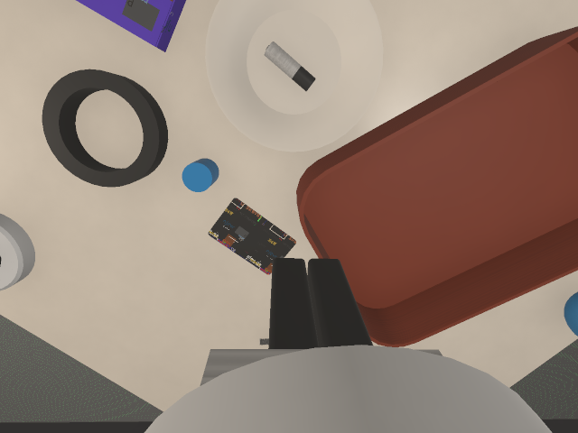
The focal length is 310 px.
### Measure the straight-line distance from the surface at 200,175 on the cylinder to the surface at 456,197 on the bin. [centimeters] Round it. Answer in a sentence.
I'd say 27 cm.

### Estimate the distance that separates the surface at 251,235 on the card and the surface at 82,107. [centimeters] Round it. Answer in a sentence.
They're about 21 cm apart.

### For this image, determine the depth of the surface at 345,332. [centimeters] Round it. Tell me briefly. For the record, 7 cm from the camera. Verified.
7 cm from the camera.

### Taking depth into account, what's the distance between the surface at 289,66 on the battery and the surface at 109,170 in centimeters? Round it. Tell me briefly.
20 cm

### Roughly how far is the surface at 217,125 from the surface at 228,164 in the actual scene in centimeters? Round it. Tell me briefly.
4 cm

